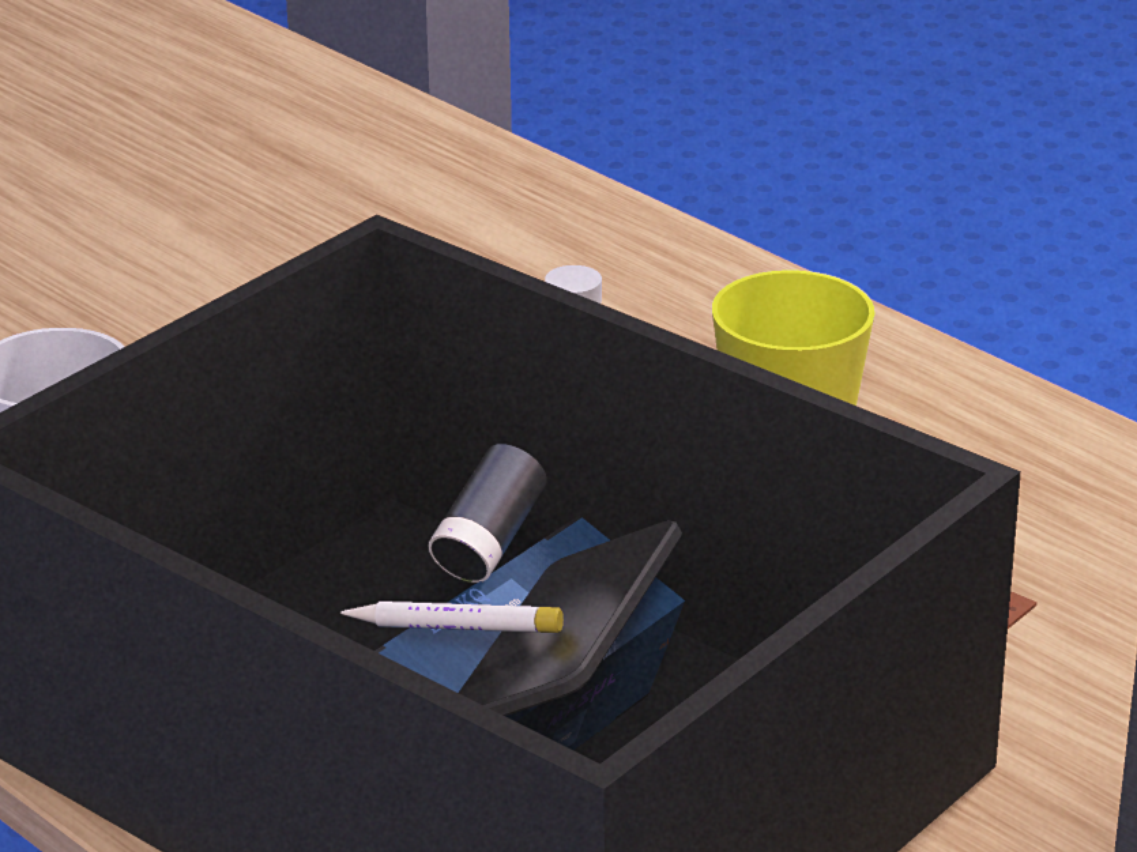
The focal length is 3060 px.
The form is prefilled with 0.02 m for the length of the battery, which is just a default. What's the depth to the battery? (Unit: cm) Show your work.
Real span ≈ 6.9 cm
Edges: (450, 573), (525, 452)
Apparent span = √((525 − 450)² + (573 − 452)²) = 142 px
Depth = focal length × real span ÷ apparent span = 3060 × 6.9 ÷ 142 = 148.7 cm
